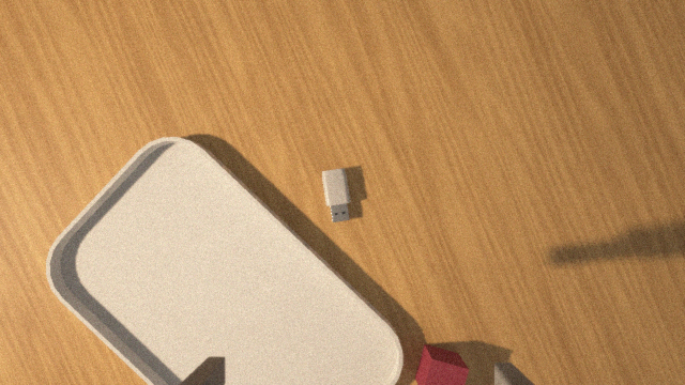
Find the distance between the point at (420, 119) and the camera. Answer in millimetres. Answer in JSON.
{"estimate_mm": 280}
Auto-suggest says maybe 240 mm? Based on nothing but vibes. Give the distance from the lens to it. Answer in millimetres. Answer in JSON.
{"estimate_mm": 280}
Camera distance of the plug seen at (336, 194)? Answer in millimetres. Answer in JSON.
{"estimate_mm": 271}
